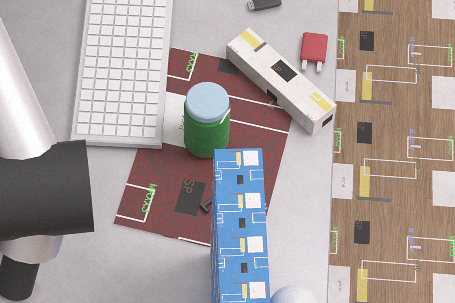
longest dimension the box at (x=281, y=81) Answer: 0.19 metres
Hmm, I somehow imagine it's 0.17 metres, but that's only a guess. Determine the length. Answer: 0.19 metres
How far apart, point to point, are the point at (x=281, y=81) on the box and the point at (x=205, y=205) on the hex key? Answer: 0.22 metres
